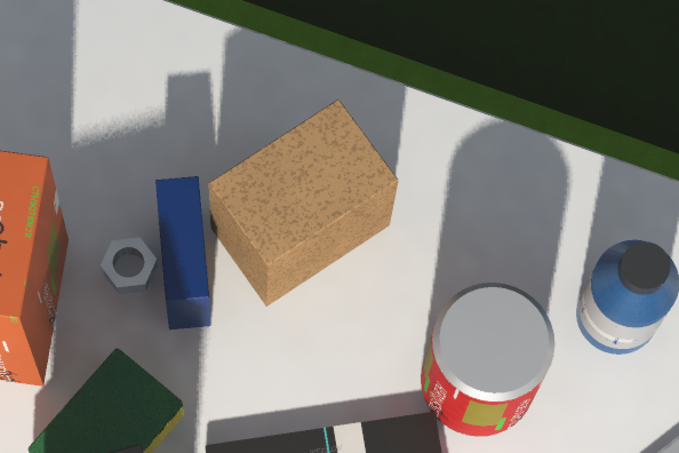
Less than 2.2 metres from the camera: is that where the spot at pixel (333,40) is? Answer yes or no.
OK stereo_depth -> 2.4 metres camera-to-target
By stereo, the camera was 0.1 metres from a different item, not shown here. no
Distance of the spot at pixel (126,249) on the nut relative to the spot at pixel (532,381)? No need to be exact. 0.3 metres
